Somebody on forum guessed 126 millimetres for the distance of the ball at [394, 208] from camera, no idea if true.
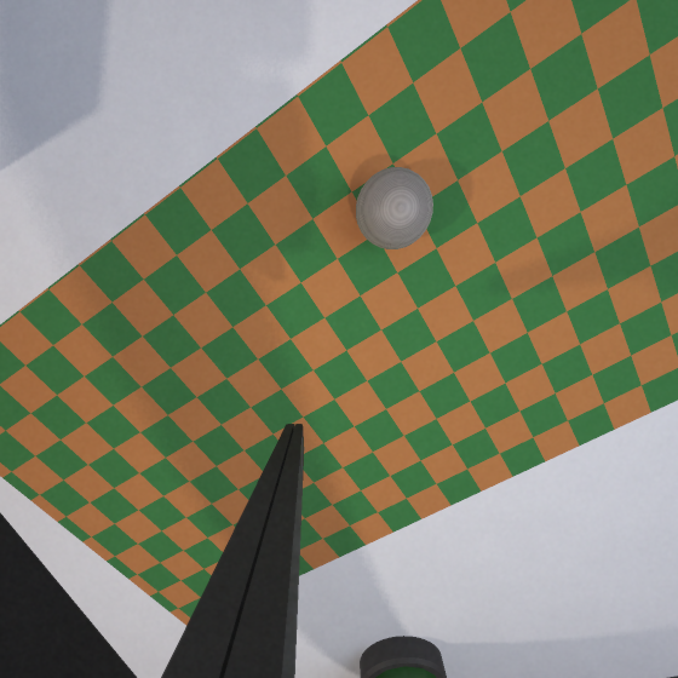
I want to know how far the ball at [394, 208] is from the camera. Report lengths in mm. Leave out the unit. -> 155
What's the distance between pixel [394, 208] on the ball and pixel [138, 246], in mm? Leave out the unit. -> 160
